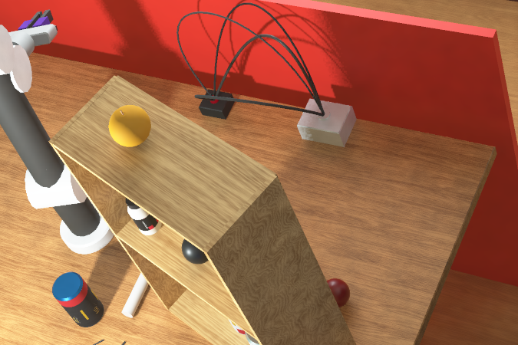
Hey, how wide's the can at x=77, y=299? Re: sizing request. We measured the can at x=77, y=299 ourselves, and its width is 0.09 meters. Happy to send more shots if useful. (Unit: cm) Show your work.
True size ≈ 9.0 cm (given)
Answer: 9.0 cm
